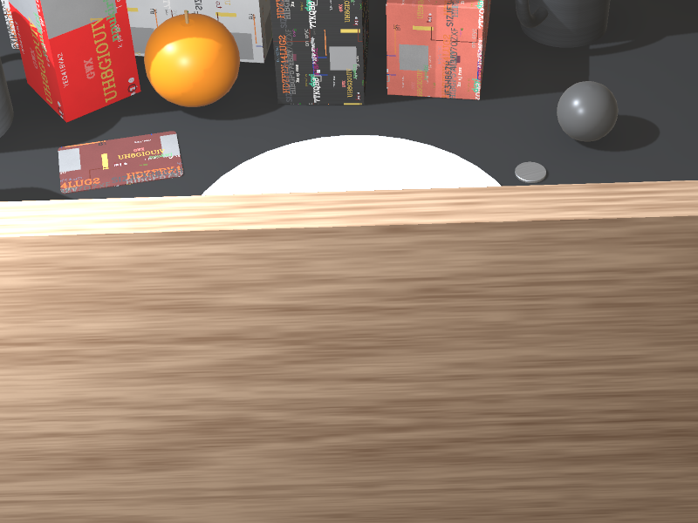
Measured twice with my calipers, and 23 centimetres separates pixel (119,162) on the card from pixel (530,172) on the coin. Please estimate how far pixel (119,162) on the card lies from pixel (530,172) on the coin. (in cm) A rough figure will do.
23 centimetres
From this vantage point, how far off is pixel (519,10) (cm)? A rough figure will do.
~79 centimetres
